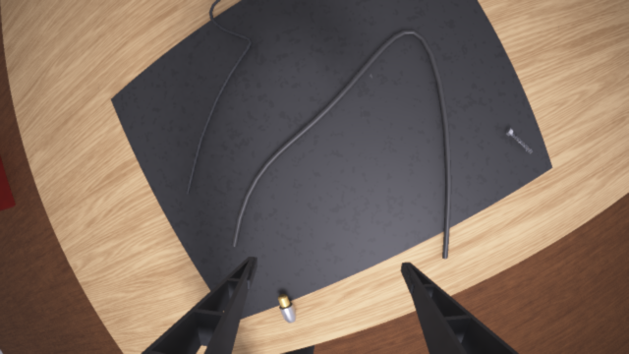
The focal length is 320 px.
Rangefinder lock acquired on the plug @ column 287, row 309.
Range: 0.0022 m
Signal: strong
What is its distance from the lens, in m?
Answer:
About 0.343 m, going by the photo. Is 0.0022 m a typo?
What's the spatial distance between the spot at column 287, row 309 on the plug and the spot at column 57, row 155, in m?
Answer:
Roughly 0.398 m in a straight line.
